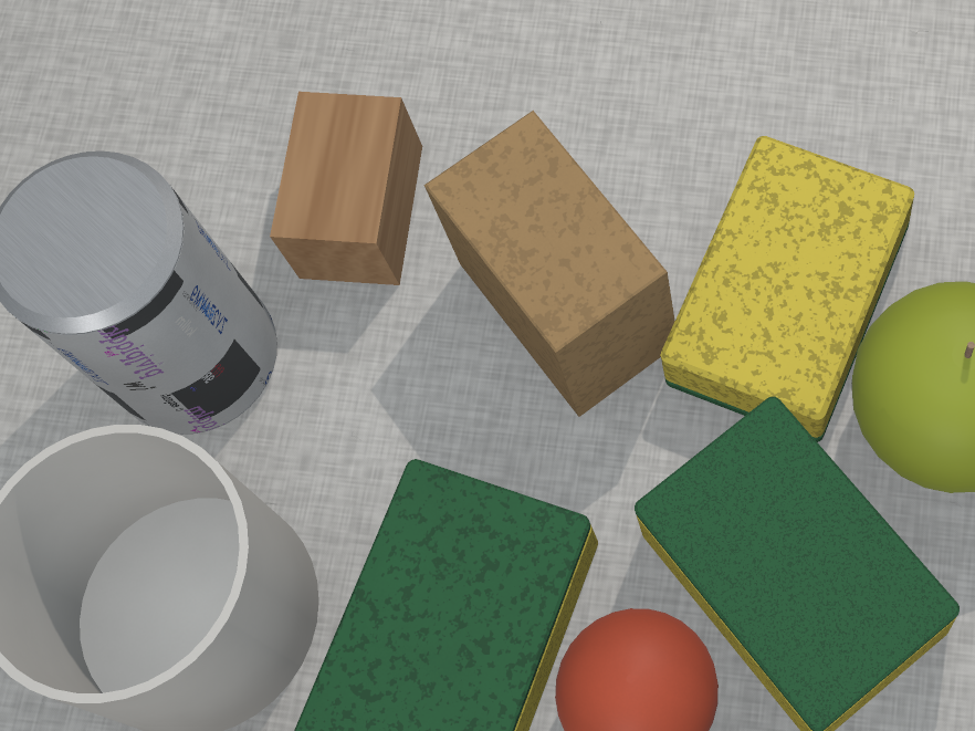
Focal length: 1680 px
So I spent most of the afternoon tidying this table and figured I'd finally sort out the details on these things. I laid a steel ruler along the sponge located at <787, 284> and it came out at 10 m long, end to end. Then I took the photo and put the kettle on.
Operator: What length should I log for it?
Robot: I think there's been a mix-up: it looks like 10 centimetres, not 10 m.
